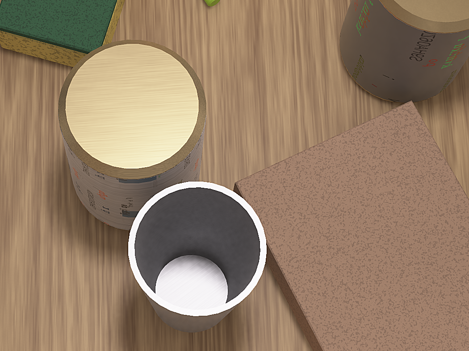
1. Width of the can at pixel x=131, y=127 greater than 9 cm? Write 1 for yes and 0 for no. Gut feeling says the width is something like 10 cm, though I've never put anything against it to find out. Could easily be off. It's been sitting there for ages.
0
